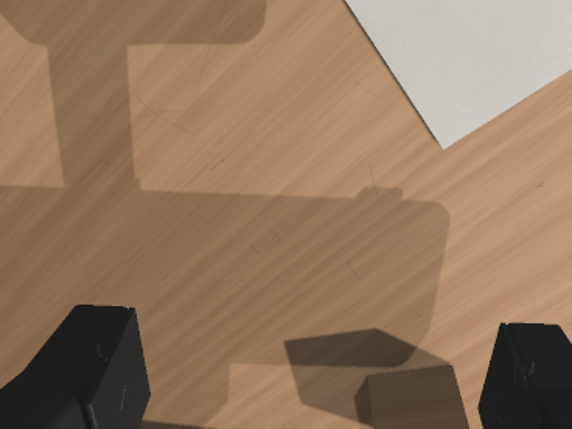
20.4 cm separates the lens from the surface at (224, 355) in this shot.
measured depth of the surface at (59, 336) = 8.2 cm.
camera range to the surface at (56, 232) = 18.1 cm.
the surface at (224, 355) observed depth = 20.4 cm.
